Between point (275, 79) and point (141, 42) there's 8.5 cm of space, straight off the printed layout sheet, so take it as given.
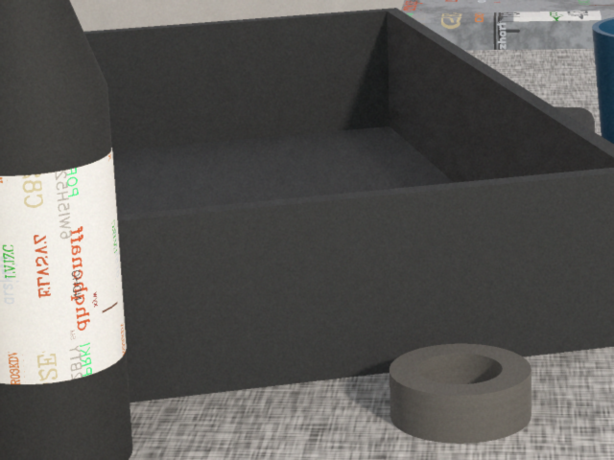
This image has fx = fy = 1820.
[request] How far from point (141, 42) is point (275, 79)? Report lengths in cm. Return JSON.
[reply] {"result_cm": 8.5}
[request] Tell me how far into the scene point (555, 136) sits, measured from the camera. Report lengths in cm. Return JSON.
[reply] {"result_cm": 83}
